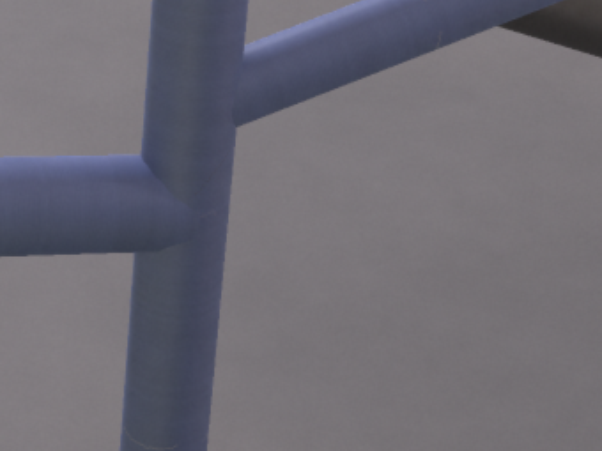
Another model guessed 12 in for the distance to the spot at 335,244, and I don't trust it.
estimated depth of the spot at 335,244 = 27.7 in
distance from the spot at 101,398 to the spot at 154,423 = 12.3 in
